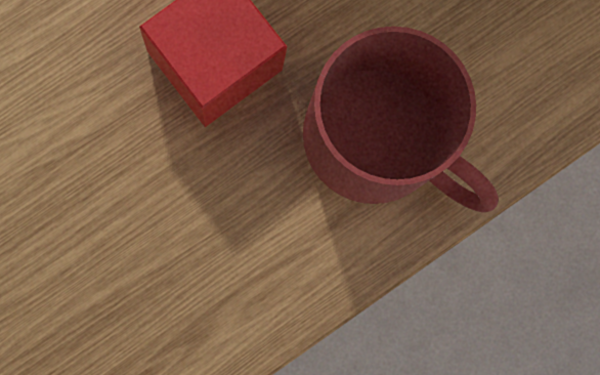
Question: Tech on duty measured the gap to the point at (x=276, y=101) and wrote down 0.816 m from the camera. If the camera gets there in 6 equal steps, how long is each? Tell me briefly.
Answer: That would be 0.136 m.

